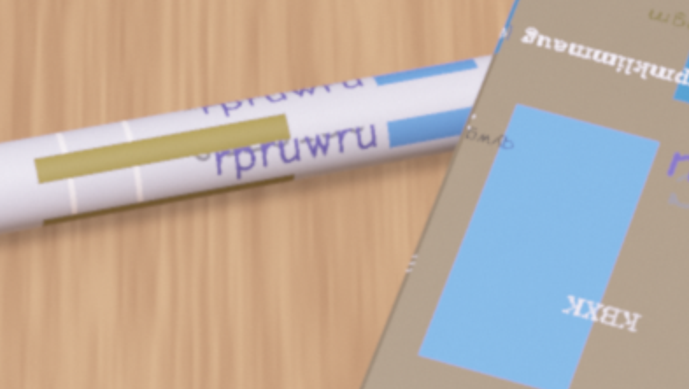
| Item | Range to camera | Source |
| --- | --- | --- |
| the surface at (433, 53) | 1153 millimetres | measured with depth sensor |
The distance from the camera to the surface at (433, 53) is 1153 millimetres.
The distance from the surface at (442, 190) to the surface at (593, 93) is 38 millimetres.
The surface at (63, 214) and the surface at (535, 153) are 124 millimetres apart.
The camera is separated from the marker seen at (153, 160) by 1113 millimetres.
